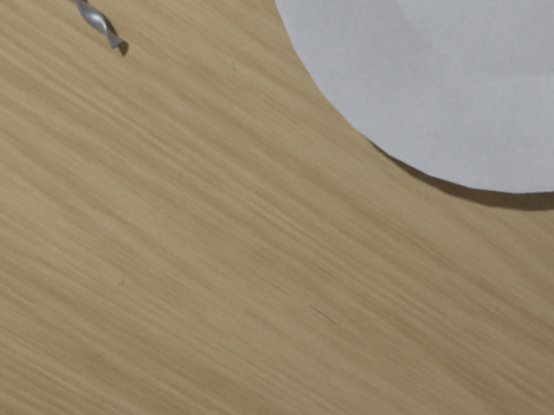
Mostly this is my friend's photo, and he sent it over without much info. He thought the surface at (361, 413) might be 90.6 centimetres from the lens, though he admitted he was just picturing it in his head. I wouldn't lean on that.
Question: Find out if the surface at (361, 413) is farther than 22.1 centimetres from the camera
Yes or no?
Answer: Yes.

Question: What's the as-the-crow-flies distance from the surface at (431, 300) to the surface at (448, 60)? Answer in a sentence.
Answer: Taking depth into account, the surface at (431, 300) and the surface at (448, 60) are 10.5 centimetres apart.

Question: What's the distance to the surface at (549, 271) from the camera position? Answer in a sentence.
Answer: In camera coordinates, the surface at (549, 271) has a depth of 25.2 centimetres.

